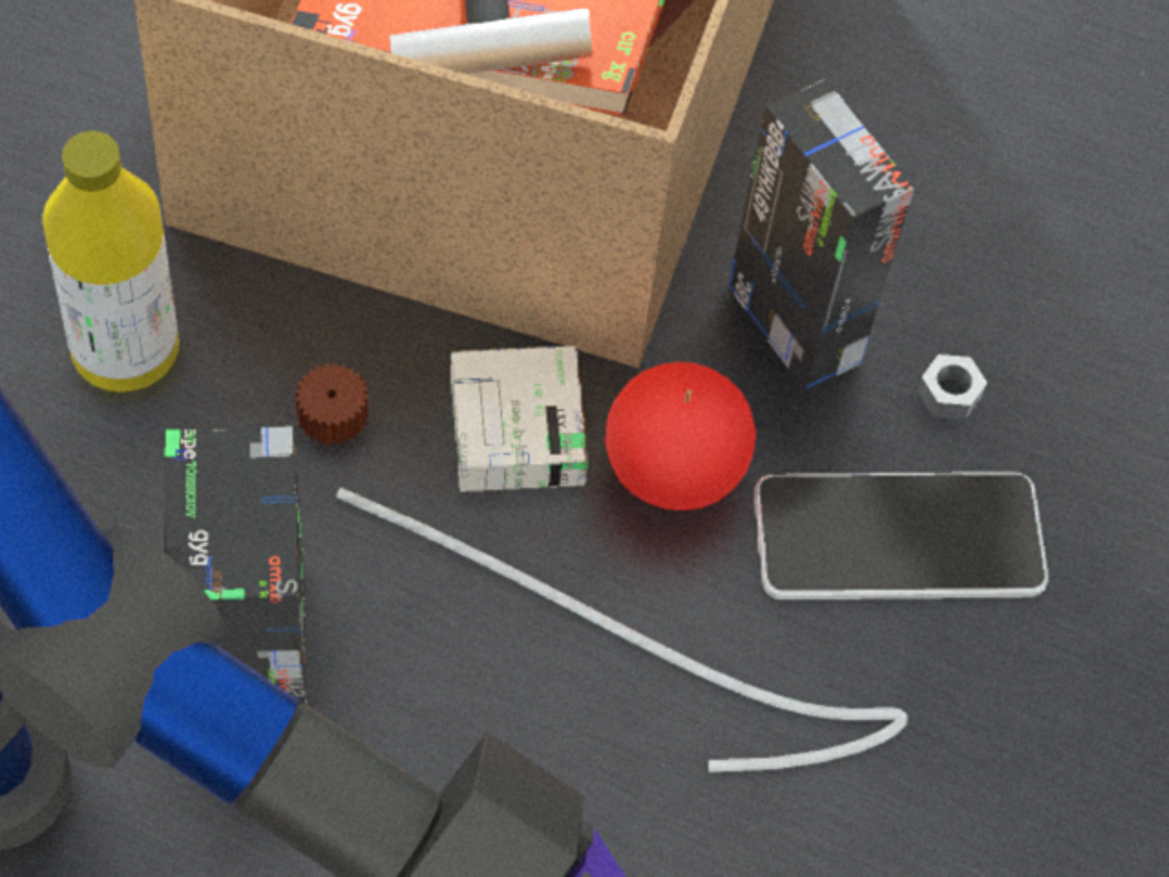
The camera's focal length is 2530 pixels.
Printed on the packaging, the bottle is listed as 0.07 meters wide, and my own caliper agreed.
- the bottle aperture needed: 0.07 meters
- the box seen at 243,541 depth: 1.45 meters
